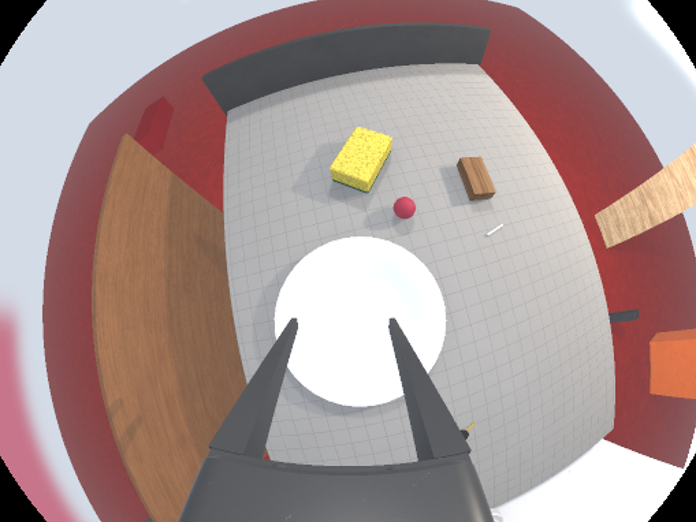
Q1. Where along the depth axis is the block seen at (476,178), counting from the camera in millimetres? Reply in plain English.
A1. In camera coordinates, the block seen at (476,178) has a depth of 372 millimetres.

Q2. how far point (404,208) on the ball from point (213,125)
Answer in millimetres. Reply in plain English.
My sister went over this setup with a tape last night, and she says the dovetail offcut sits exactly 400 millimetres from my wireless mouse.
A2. Going straight from point (404,208) on the ball to point (213,125) covers 2024 millimetres.

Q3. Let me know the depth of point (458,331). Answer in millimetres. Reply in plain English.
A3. The distance from the camera to point (458,331) is 342 millimetres.

